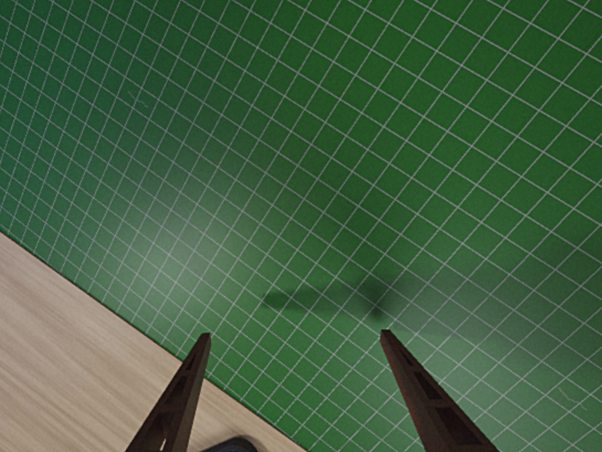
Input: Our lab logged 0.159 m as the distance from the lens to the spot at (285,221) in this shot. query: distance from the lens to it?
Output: 0.159 m
